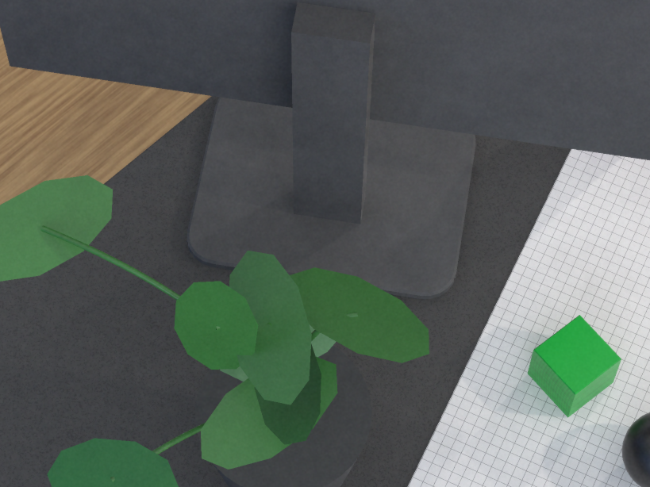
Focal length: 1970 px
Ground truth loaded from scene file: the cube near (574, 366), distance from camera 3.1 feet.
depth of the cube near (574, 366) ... 3.1 feet.
